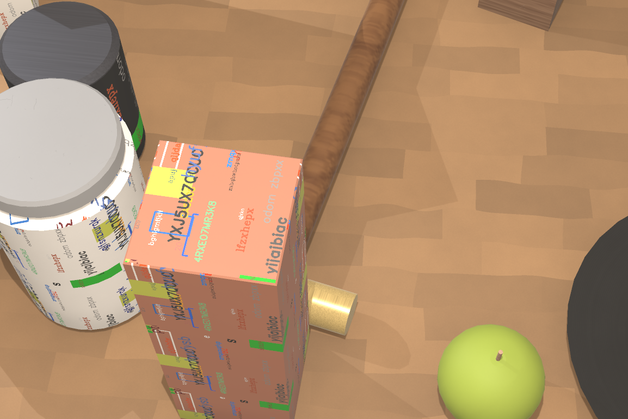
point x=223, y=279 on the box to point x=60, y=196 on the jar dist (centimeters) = 12.5
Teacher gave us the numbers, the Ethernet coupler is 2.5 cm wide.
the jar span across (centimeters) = 8.7
